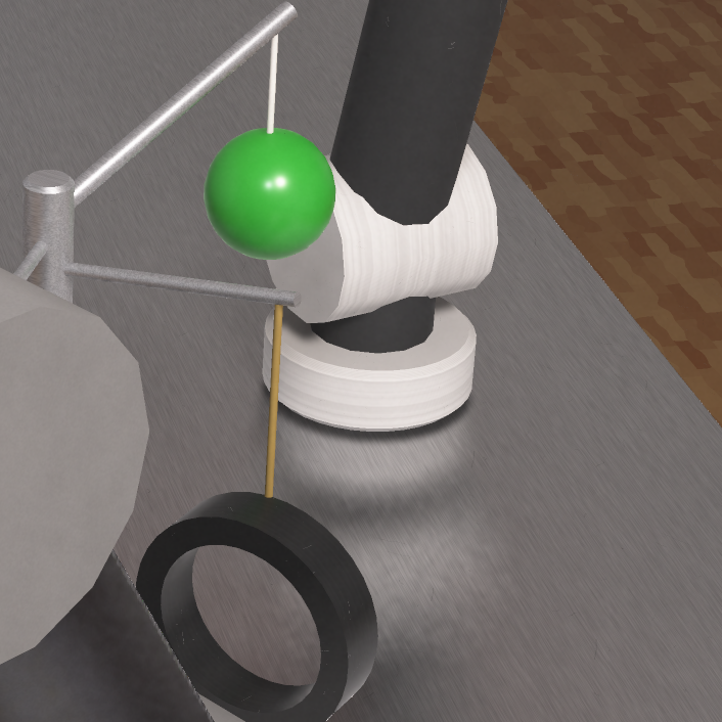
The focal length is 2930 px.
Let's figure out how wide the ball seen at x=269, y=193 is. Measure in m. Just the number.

0.056

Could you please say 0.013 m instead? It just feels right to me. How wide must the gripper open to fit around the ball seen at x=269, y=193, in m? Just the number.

0.056

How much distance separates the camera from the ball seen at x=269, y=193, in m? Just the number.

1.231

